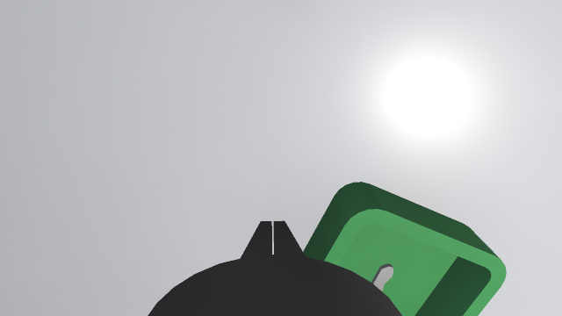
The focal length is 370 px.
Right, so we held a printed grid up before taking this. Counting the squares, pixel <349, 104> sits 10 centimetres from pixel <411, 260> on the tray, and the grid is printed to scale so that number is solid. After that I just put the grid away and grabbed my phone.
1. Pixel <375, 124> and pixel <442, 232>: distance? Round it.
6 centimetres
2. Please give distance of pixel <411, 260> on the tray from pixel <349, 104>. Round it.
10 centimetres
